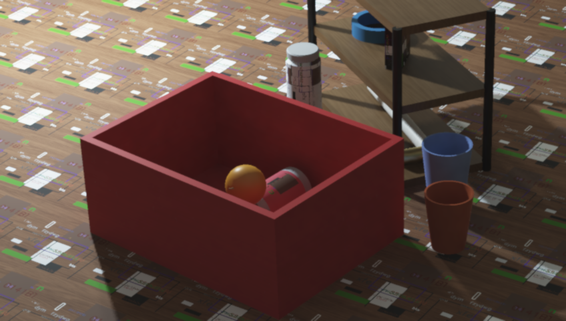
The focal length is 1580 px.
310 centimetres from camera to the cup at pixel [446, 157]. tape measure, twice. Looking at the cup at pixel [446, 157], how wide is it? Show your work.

Distance from the camera = 310.0 cm (given)
Opposite edges: (423, 160), (470, 157)
Apparent size = √((470 - 423)² + (160 - 157)²) = 47 px
Actual size = distance from the camera · apparent size / focal length = 310.0 · 47 / 1580 = 9.2 cm
